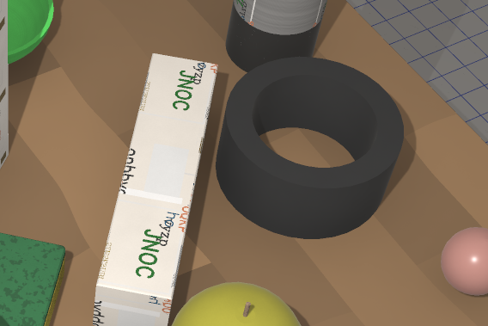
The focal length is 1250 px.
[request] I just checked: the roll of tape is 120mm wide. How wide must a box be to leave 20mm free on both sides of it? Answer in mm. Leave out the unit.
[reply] 160
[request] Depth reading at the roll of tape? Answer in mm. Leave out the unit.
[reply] 933
